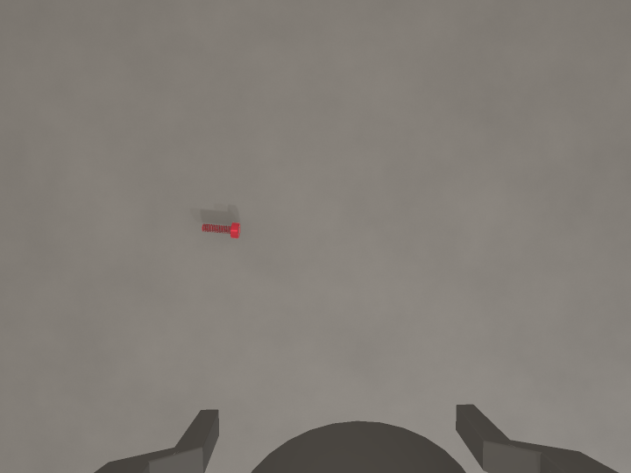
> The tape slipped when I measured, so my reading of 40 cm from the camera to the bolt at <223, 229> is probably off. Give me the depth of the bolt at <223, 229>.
30.1 cm.
